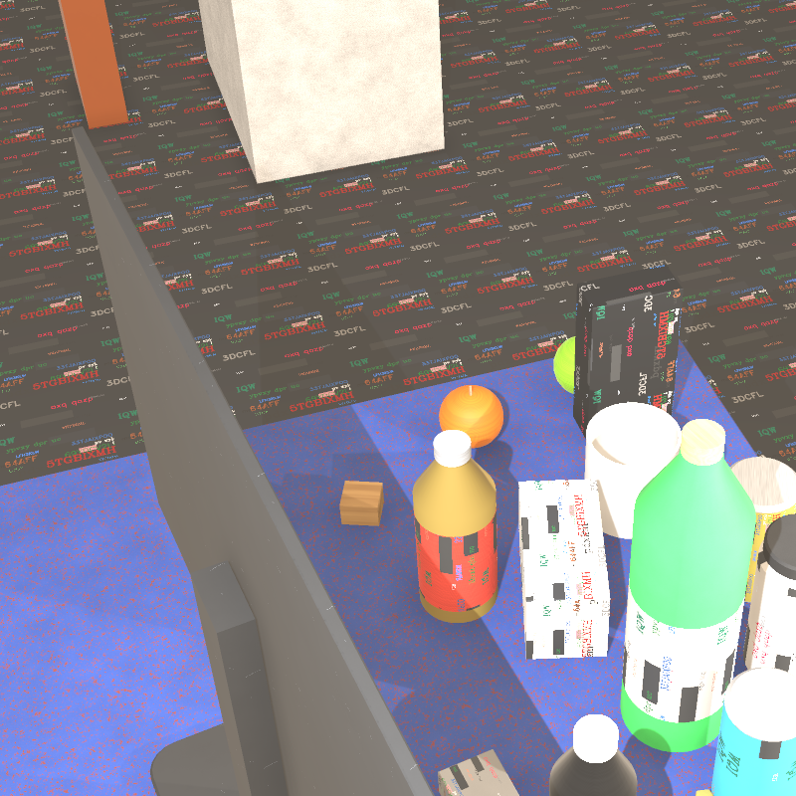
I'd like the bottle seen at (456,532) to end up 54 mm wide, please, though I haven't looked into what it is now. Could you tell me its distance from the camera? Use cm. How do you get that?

Physical size ≈ 6.6 cm
Opposite edges: (415, 527), (496, 525)
Size in the image = √((496 − 415)² + (527 − 525)²) = 81 px
Focal length ≈ 1520 px
Distance from the camera = focal length × physical size / size in the image = 1520 × 6.6 / 81 = 123.9 cm
